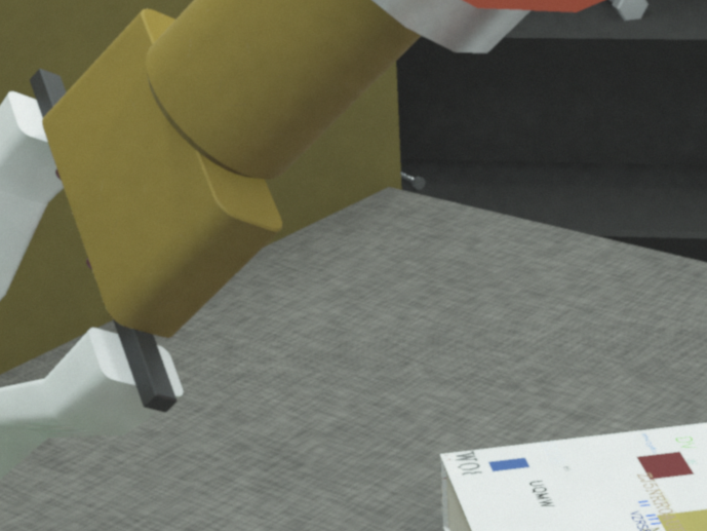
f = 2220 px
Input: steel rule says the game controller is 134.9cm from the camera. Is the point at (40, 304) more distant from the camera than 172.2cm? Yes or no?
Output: No
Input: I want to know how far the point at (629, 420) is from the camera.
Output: 101.5cm
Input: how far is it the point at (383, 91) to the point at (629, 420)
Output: 34cm
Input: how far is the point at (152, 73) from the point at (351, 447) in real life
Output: 43.4cm
